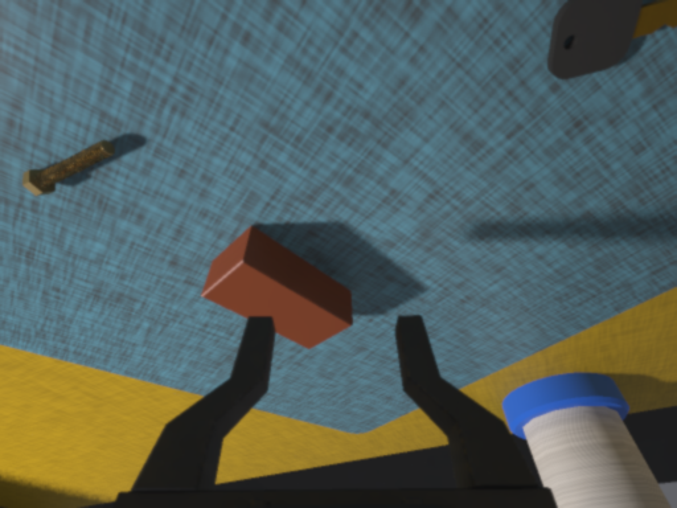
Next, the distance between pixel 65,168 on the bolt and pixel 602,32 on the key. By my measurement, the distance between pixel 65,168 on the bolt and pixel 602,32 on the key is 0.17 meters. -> 0.17 meters.
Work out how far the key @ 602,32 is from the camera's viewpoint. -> ~0.097 meters.
